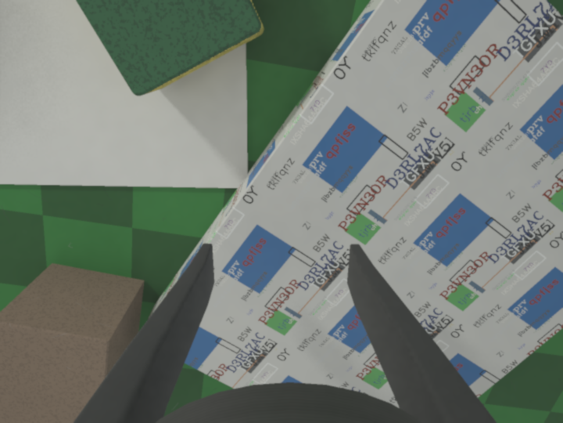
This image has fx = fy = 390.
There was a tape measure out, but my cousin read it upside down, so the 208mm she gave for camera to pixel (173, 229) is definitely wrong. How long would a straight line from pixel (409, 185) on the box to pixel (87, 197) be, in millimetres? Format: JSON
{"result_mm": 179}
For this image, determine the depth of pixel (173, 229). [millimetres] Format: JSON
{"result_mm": 235}
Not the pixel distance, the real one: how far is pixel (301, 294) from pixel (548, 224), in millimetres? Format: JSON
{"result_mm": 131}
